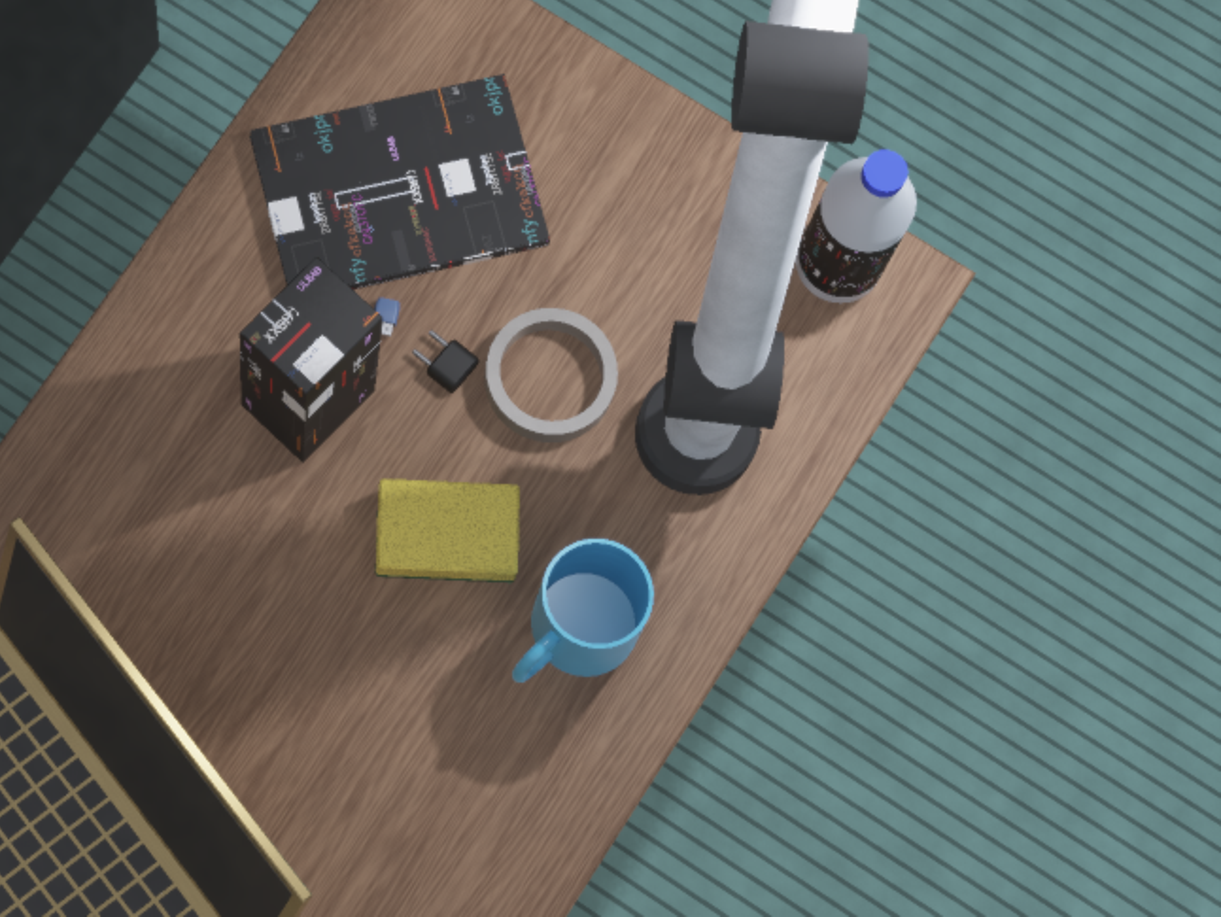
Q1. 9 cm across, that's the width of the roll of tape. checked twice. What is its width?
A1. 9 cm

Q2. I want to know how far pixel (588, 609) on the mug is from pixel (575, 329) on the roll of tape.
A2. 19 cm

